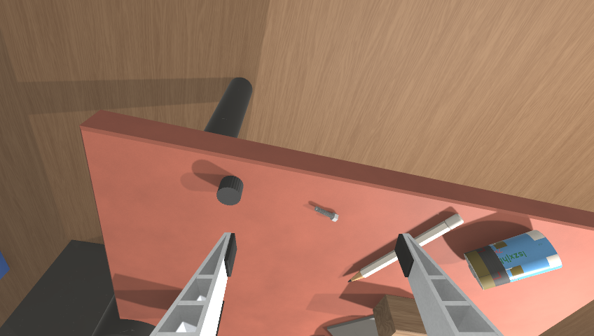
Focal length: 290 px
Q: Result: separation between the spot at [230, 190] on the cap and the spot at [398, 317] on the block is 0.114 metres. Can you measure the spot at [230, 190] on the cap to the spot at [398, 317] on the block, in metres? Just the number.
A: 0.114
